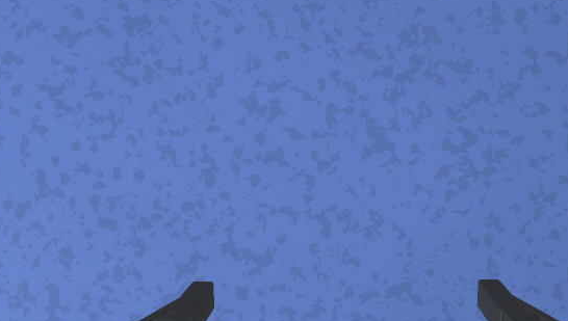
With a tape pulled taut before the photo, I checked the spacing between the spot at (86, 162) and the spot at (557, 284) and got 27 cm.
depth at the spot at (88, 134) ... 25 cm
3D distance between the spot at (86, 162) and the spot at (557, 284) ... 27 cm
